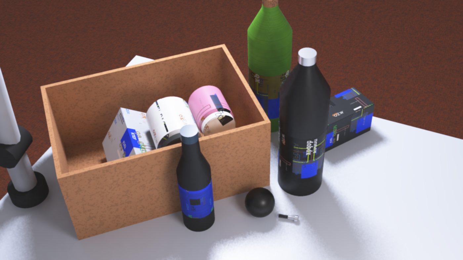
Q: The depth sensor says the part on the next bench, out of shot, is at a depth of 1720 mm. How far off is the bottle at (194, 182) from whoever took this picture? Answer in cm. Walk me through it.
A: True span ≈ 5.8 cm
Opposite edges: (177, 179), (211, 176)
Apparent span = √((211 − 177)² + (179 − 176)²) = 34 px
Focal length ≈ 600 px
Depth = focal length × true span ÷ apparent span = 600 × 5.8 ÷ 34 = 102.4 cm
